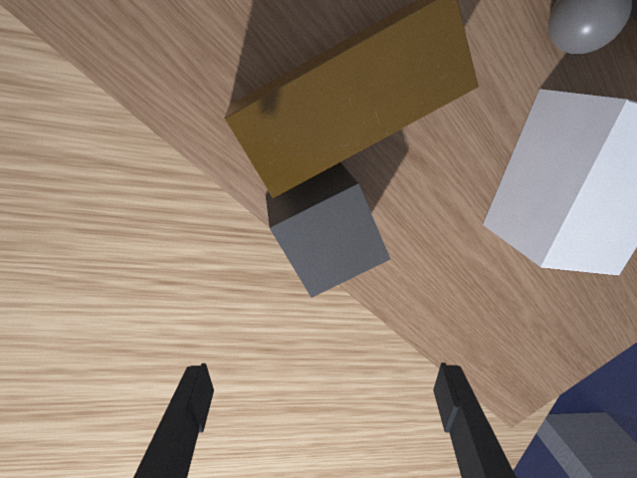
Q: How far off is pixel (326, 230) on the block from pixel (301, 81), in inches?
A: 2.9
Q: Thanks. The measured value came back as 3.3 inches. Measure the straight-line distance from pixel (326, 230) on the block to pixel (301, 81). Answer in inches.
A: 3.3
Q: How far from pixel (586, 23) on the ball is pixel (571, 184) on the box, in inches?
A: 3.7
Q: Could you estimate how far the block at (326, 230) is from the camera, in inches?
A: 8.7
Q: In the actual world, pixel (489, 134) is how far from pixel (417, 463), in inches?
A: 15.6
